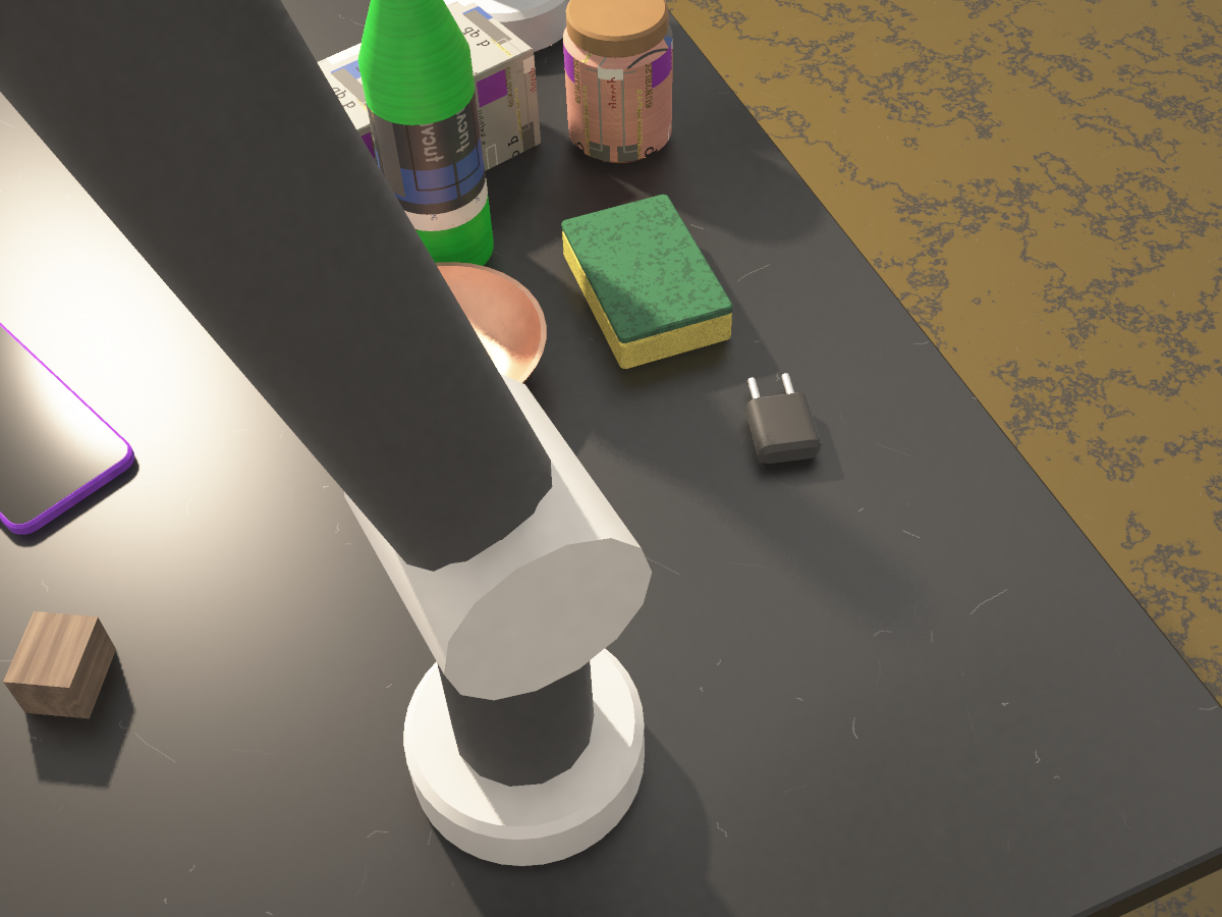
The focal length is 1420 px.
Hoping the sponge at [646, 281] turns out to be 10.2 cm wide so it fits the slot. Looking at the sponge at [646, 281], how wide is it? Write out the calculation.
Distance from the camera ≈ 81.1 cm
Edges: (590, 308), (701, 251)
Apparent size = √((701 - 590)² + (308 - 251)²) = 125 px
True size = distance from the camera × apparent size / focal length = 81.1 × 125 / 1420 = 7.1 cm
